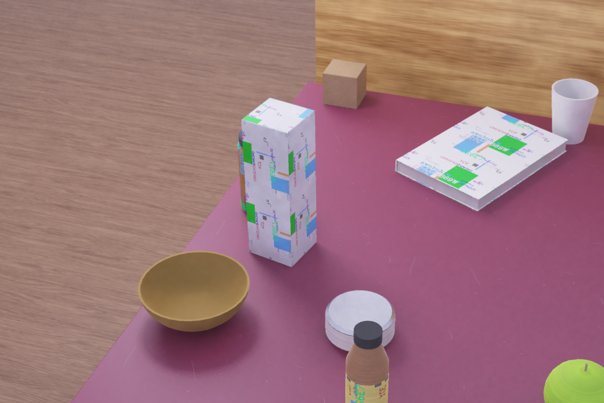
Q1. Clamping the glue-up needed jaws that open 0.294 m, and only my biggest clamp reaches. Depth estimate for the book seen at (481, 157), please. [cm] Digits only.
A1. 155.8

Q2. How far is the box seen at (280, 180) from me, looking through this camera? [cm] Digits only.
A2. 130.7

